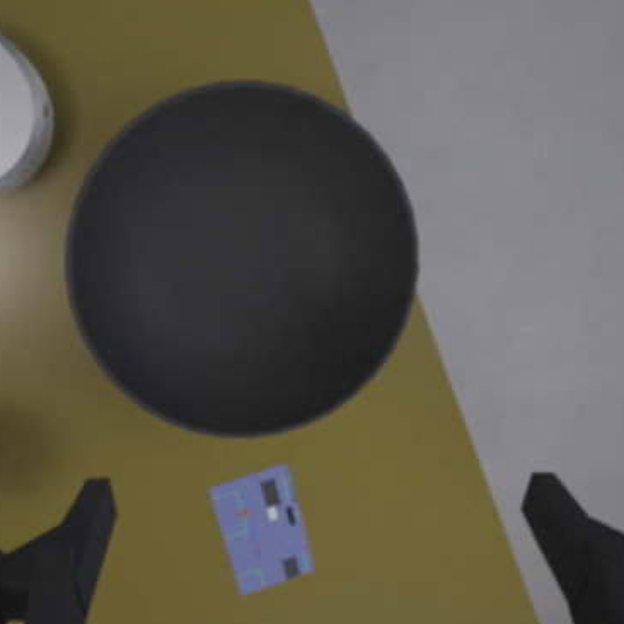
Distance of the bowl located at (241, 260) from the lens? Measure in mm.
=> Roughly 336 mm from the viewpoint.
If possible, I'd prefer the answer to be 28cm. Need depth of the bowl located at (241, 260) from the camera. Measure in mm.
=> 336 mm, roughly.
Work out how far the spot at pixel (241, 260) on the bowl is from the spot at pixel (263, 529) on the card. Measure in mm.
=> Close to 184 mm.
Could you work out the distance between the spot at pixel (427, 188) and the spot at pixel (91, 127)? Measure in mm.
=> Estimated: 1094 mm.
